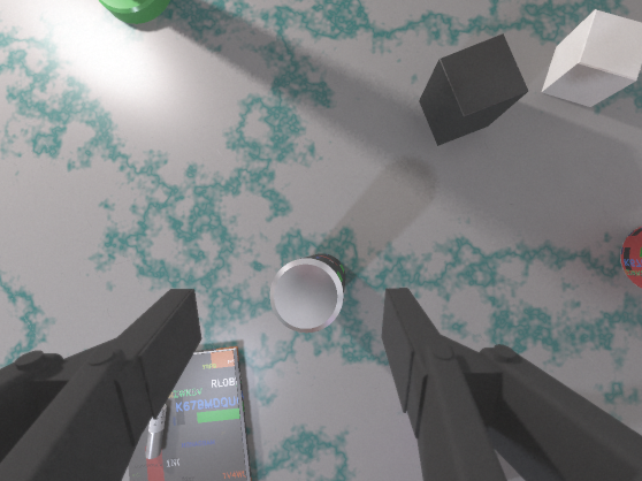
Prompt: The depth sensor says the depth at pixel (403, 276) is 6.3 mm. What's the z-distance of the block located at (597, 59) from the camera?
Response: Roughly 266 mm.

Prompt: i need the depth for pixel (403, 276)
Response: About 337 mm, going by the photo. Is 6.3 mm a typo?

